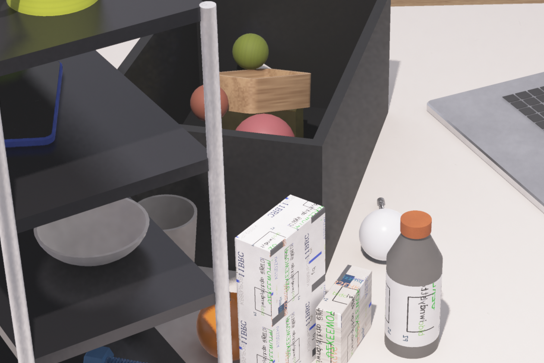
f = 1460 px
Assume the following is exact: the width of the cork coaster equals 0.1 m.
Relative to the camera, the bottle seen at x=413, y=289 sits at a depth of 1.4 m.
